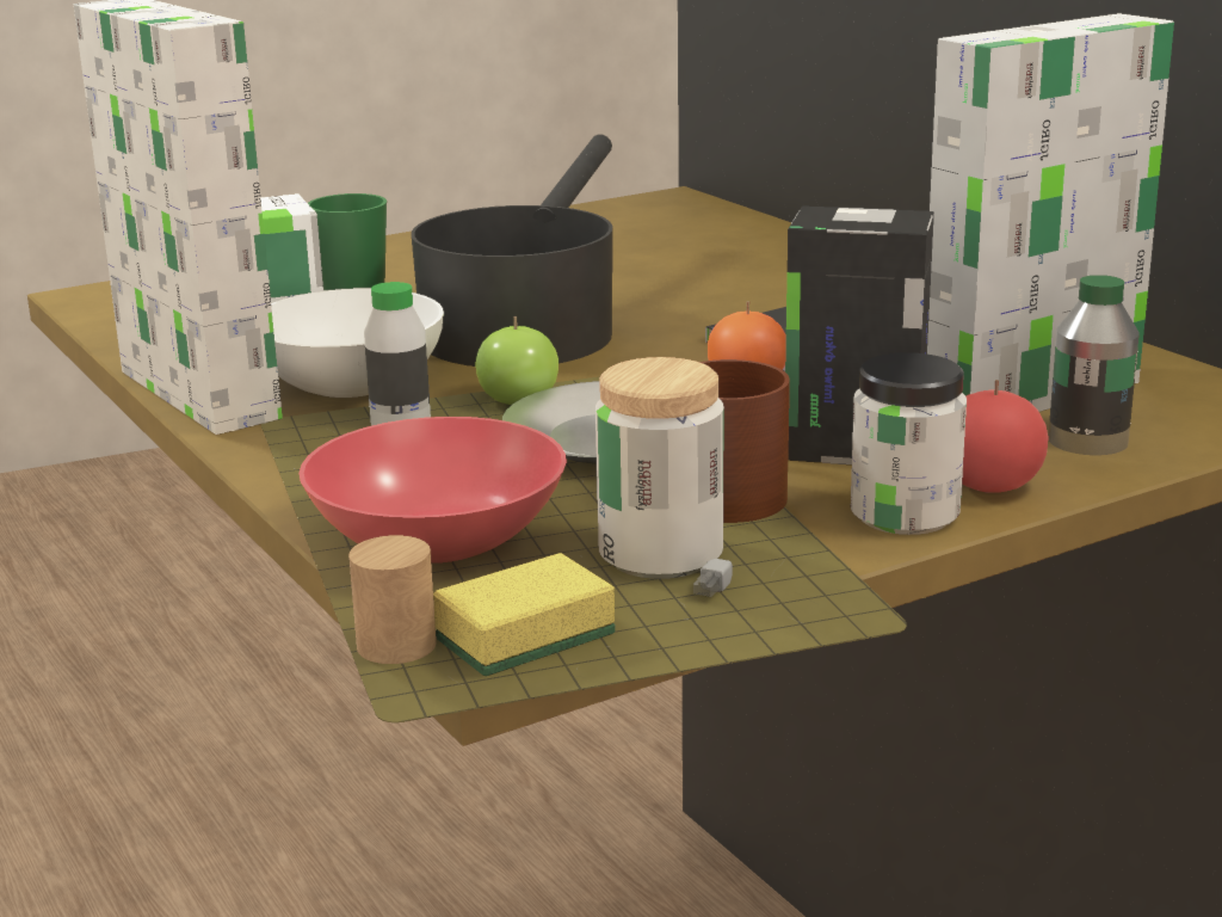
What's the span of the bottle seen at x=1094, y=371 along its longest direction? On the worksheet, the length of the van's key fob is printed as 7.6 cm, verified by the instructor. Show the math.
Distance from the camera ≈ 122.0 cm
Edges: (1086, 454), (1103, 275)
Span in the image = sqrt((1103 - 1086)^2 + (454 - 275)^2) = 180 px
Focal length ≈ 1750 px
Real span = distance from the camera * span in the image / focal length = 122.0 * 180 / 1750 = 12.5 cm
